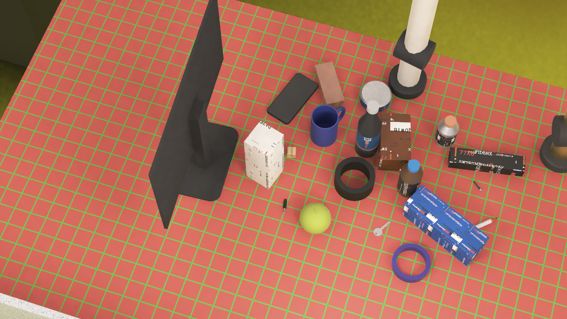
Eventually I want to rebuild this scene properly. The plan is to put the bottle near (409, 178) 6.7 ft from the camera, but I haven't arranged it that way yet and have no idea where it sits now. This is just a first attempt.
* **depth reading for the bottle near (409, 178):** 8 ft
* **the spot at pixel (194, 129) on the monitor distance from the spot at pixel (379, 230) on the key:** 1.8 ft
